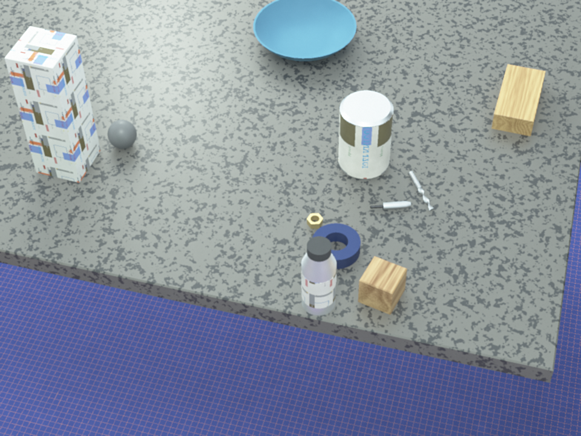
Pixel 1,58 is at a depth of 1.68 m.
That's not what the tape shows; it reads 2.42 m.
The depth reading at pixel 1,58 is 2.42 m.
